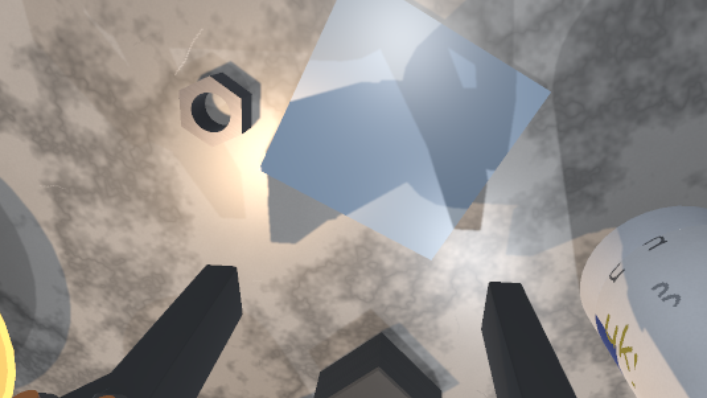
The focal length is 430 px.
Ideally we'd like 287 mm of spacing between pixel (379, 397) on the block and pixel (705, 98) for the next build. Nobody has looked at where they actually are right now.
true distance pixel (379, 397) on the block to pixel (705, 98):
149 mm
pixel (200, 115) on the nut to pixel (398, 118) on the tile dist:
64 mm
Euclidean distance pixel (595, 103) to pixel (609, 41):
18 mm
